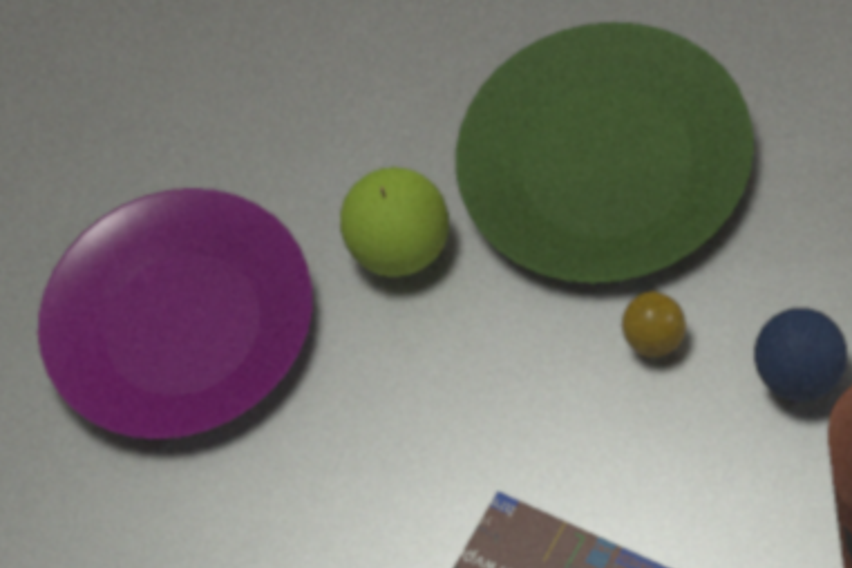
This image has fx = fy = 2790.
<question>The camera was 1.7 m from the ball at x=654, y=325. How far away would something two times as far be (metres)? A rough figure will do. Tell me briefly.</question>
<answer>That would be 3.4 m.</answer>
